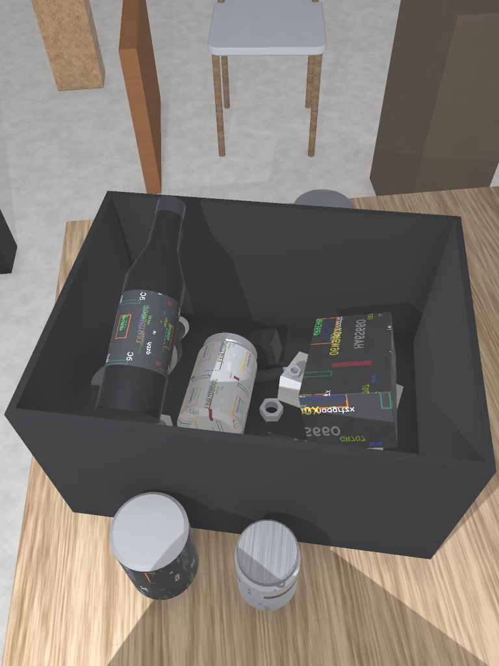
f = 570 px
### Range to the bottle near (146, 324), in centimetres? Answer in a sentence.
It's roughly 52.5 cm from the lens.

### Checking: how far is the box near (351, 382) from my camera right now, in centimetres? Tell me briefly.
About 54.3 cm.

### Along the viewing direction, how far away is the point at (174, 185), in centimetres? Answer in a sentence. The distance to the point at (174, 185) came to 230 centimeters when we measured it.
The answer is 230 cm.

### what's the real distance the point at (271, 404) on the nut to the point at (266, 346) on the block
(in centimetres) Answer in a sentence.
I get 7.4 cm.

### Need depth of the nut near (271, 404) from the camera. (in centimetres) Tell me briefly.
71.9 cm.

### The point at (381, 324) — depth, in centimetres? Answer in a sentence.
That's 62.8 cm.

